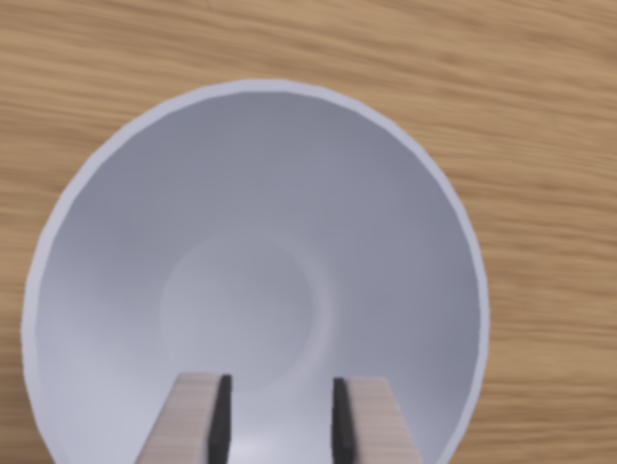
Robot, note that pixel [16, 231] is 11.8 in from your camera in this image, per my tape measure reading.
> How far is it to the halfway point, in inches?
5.9 in
